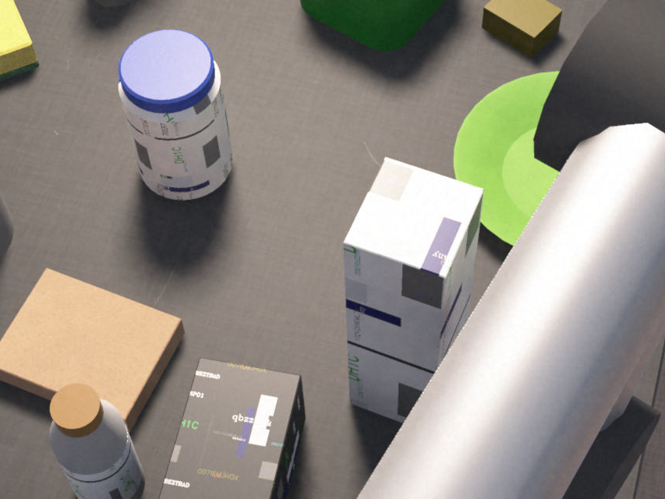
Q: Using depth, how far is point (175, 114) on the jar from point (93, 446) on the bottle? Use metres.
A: roughly 0.25m
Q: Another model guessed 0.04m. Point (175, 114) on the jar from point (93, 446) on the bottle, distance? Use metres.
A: roughly 0.25m
